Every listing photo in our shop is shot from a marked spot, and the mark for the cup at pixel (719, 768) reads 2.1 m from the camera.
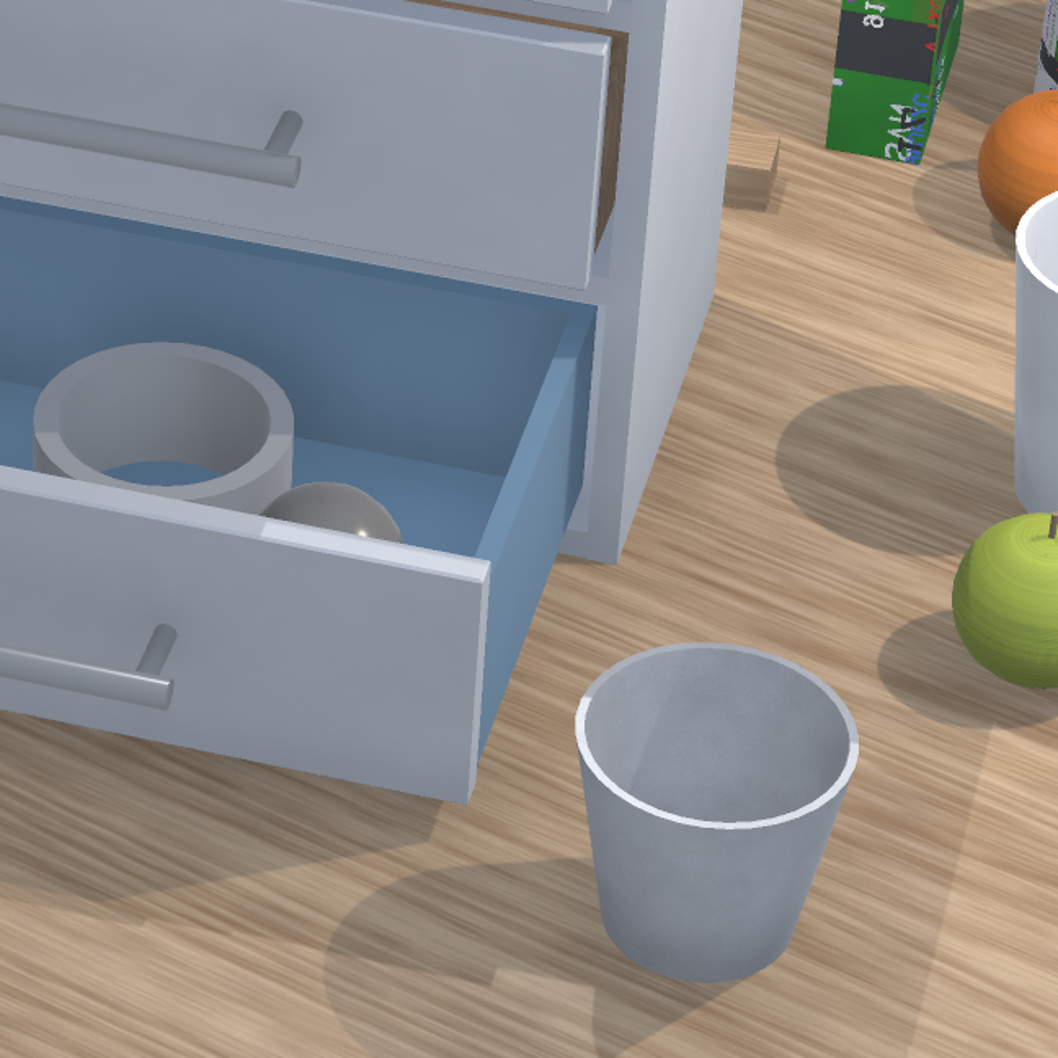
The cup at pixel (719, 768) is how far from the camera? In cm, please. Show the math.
Distance from the camera = 210.0 cm (from the question)
There's nothing to calculate: the depth is 210.0 cm.
